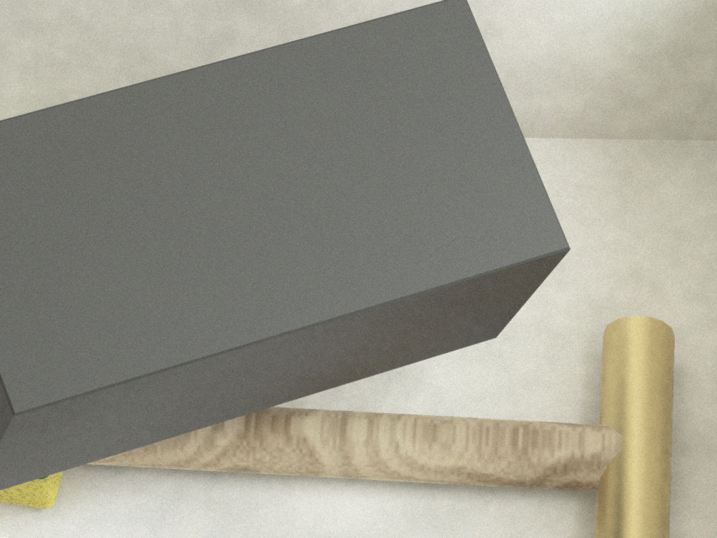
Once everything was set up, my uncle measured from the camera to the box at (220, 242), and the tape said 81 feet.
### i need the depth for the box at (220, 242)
Roughly 4.2 feet. The 81 feet figure must have the wrong number or unit.

